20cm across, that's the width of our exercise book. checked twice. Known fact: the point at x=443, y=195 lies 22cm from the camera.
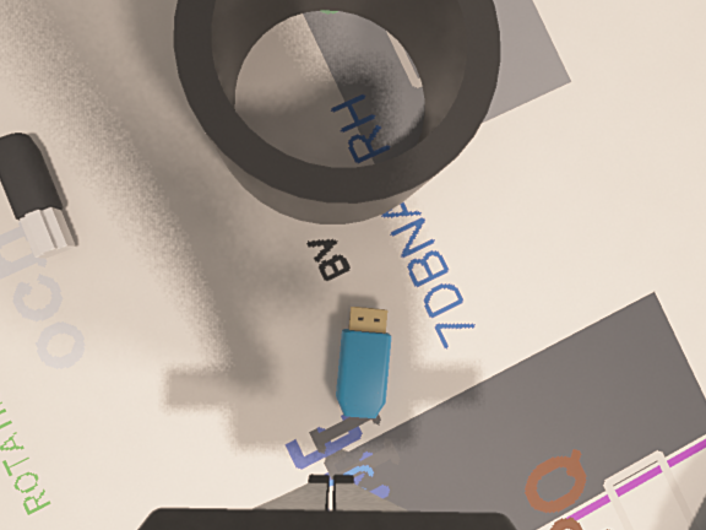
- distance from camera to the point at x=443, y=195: 22cm
